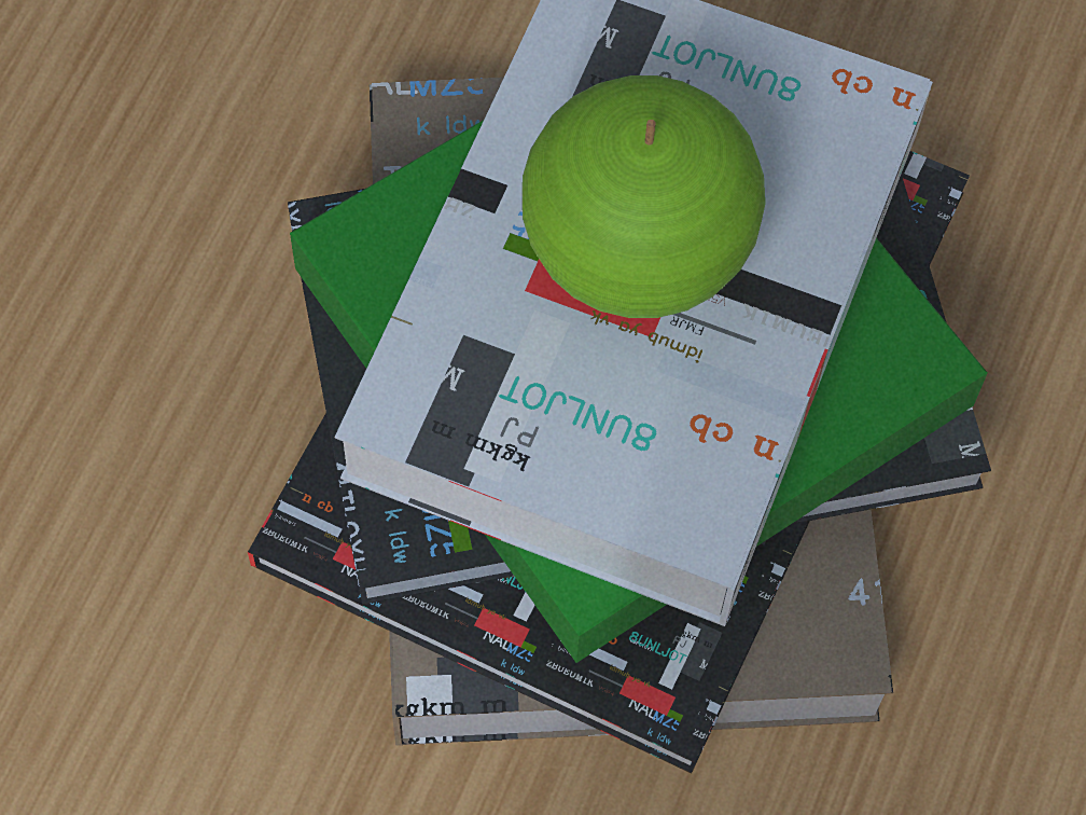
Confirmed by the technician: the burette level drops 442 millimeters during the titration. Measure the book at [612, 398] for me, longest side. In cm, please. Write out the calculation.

Depth: about 79.9 cm
Opposite edges: (523, 548), (732, 12)
Span in the image = sqrt((732 - 523)^2 + (548 - 12)^2) = 575 px
Focal length: about 2550 px
True span = depth * span in the image / focal length = 79.9 * 575 / 2550 = 18.0 cm
